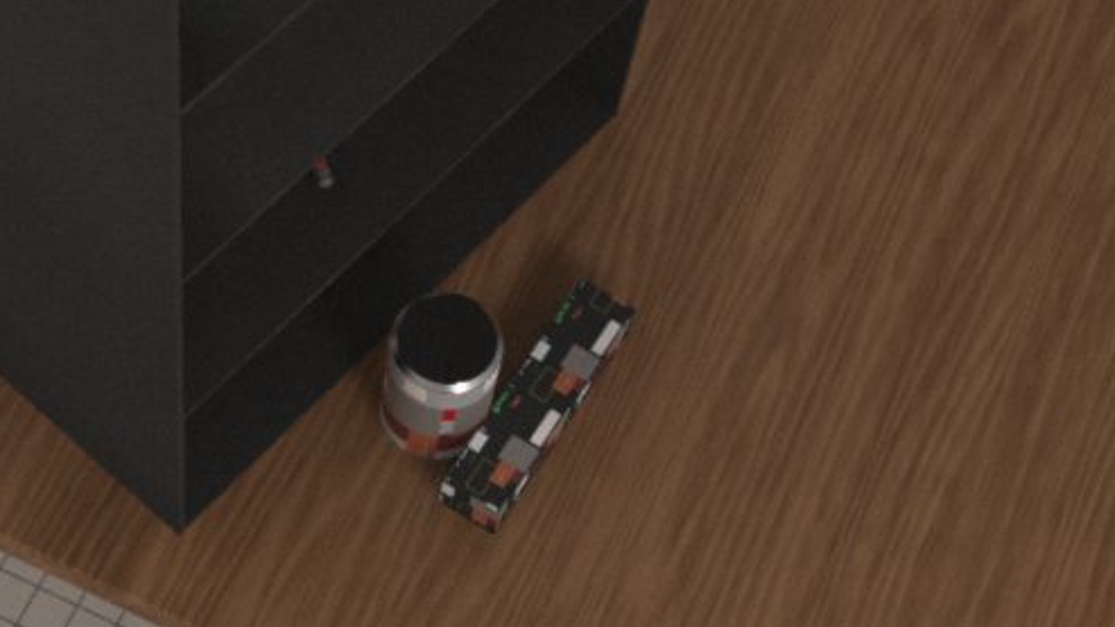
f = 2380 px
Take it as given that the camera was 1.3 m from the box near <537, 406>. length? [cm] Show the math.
Depth = 130.0 cm (as stated)
Endpoints: (463, 515), (611, 295)
Span in the image = √((611 − 463)² + (515 − 295)²) = 265 px
True span = depth × span in the image ÷ focal length = 130.0 × 265 ÷ 2380 = 14.5 cm
